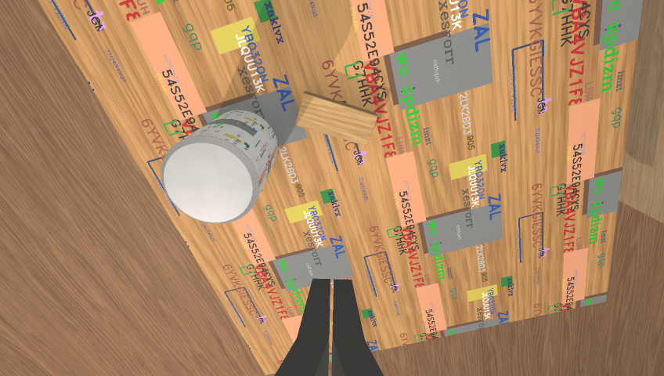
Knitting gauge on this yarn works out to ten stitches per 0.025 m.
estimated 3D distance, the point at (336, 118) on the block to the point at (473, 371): 1.773 m
